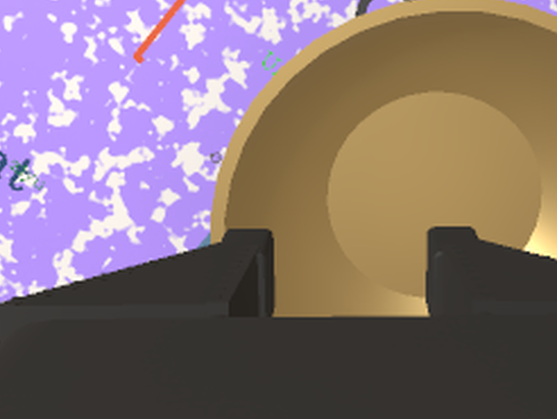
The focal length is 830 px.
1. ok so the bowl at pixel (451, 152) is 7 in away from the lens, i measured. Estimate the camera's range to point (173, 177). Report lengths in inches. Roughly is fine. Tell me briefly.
Point (173, 177) is at a depth of 7 in.
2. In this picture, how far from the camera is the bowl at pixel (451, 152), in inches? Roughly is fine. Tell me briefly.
Seen from the camera, the bowl at pixel (451, 152) lies at a depth of 7 in.
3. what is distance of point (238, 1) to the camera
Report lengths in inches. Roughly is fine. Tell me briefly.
Seen from the camera, point (238, 1) lies at a depth of 7 in.
